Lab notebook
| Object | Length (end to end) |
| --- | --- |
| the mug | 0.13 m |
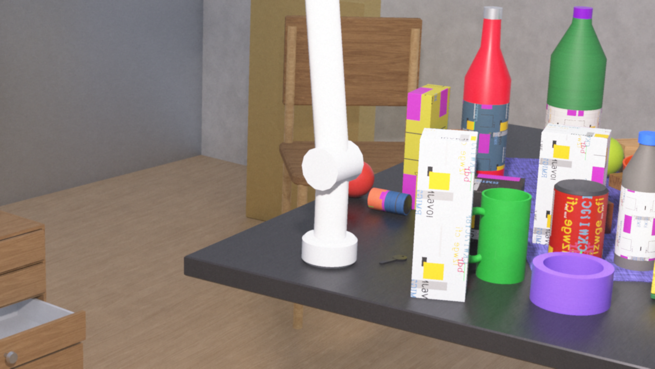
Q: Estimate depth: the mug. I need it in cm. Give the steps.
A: True size = 13.0 cm, as given
Endpoints: (495, 282), (503, 188)
Size in pixels = sqrt((503 - 495)**2 + (282 - 188)**2) = 94 px
Focal length ~ 1270 px
Depth = focal length * true size / size in pixels = 1270 * 13.0 / 94 = 175.6 cm
